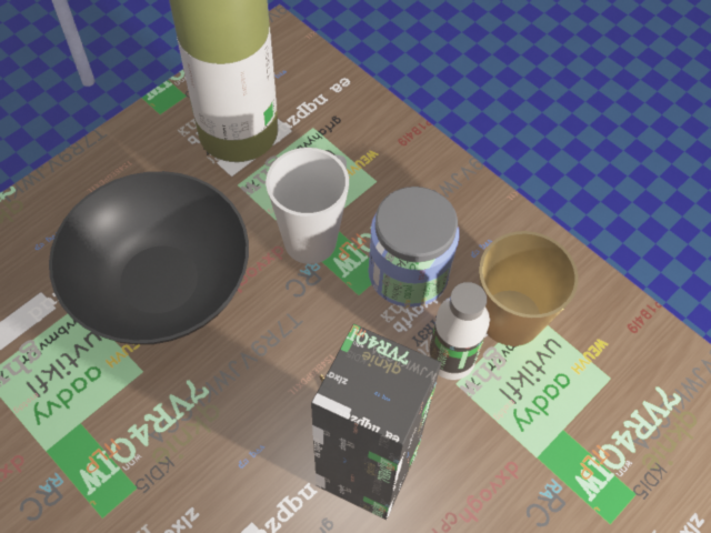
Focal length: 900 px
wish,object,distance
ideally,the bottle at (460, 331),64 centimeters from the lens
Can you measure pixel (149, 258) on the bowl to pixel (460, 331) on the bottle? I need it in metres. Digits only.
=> 0.333
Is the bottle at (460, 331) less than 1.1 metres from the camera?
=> Yes
